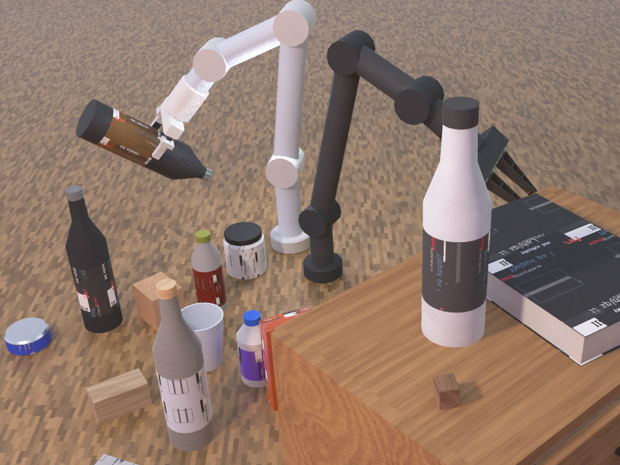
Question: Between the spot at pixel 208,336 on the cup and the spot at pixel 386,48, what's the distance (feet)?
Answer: The direct distance between the spot at pixel 208,336 on the cup and the spot at pixel 386,48 works out to 6.2 feet.

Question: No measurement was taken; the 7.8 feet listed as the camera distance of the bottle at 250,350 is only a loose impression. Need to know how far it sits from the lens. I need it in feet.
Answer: In camera coordinates, the bottle at 250,350 has a depth of 4.7 feet.

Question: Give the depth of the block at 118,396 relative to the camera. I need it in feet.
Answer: The block at 118,396 has a depth from the camera of 4.6 feet.

